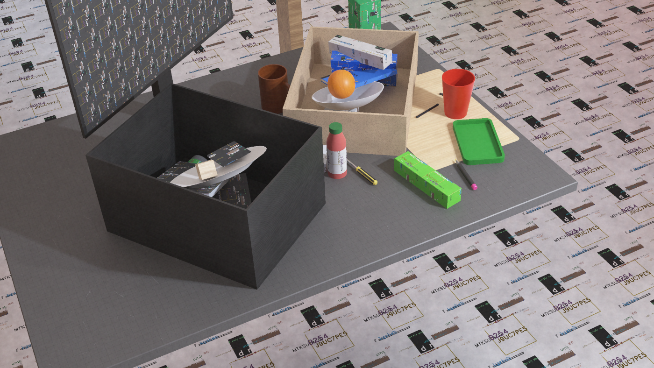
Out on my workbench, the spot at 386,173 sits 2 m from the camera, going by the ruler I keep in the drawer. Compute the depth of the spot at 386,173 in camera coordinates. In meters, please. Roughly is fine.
2 m
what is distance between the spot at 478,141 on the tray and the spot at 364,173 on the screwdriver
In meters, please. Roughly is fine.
around 0.3 m
